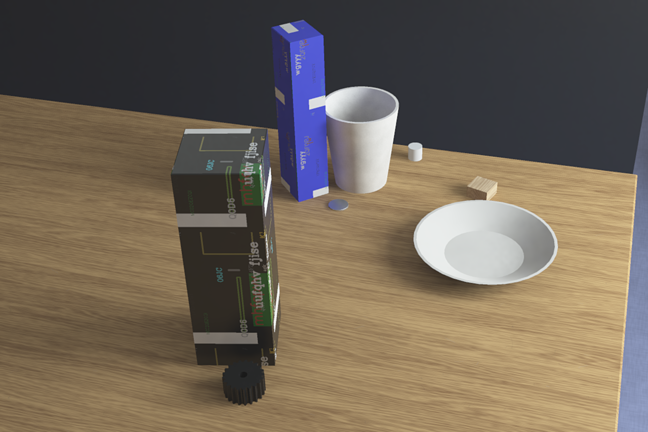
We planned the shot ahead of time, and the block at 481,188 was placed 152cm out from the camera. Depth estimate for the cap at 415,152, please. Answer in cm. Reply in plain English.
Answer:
The distance between the lens and the cap at 415,152 is 162cm.
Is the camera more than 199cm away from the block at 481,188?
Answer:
no
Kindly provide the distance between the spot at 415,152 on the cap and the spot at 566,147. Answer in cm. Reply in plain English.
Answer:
Going straight from the spot at 415,152 on the cap to the spot at 566,147 covers 63cm.
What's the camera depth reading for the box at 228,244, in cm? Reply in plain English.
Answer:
In camera coordinates, the box at 228,244 has a depth of 113cm.
